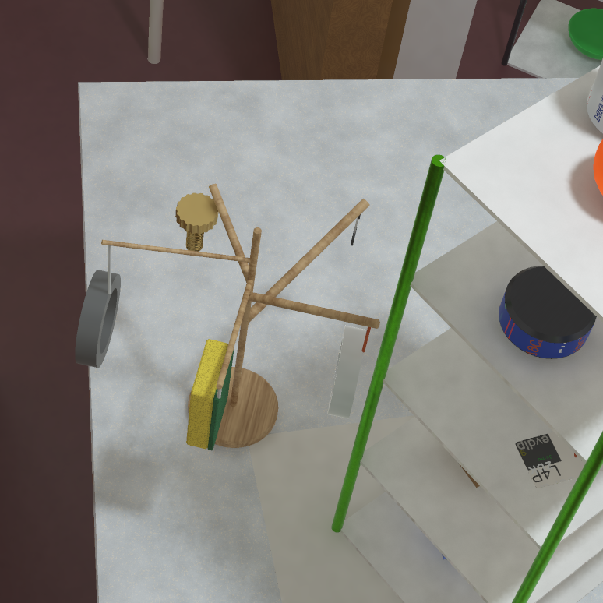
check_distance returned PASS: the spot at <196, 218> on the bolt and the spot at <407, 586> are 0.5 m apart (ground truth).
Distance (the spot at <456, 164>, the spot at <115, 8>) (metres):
2.26
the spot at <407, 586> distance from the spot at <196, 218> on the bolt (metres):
0.5
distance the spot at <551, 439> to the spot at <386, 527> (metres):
0.37
